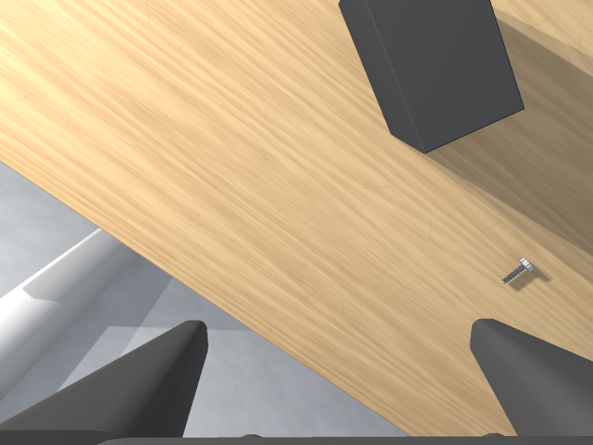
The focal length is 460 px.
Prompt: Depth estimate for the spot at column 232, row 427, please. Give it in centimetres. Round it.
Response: Around 68 cm

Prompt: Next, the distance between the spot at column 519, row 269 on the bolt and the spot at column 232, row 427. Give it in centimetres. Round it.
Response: Around 50 cm

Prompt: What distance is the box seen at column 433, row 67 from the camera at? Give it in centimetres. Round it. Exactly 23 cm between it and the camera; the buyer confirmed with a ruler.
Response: 23 cm

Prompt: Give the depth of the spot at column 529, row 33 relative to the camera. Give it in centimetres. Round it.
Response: Around 32 cm

